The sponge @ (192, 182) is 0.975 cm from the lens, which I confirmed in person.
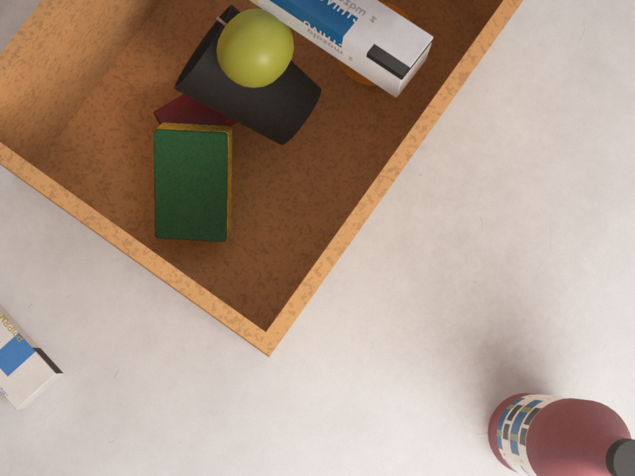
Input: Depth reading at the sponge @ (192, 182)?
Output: I think there's been a mix-up: it looks like 0.975 metres, not 0.975 cm.
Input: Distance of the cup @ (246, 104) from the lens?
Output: 0.942 metres
